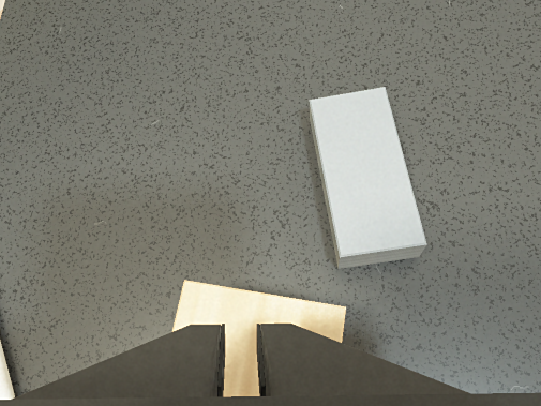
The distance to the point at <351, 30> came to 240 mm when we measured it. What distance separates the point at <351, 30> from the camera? 240 mm
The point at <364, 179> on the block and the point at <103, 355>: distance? 118 mm
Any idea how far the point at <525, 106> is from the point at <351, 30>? 80 mm
